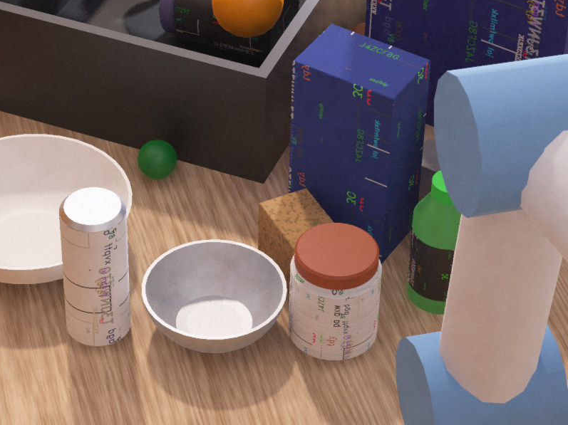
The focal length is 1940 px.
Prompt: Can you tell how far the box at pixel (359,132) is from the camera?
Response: 1.6 m

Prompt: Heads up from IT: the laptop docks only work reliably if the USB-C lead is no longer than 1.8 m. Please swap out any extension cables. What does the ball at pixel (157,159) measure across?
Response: 0.04 m

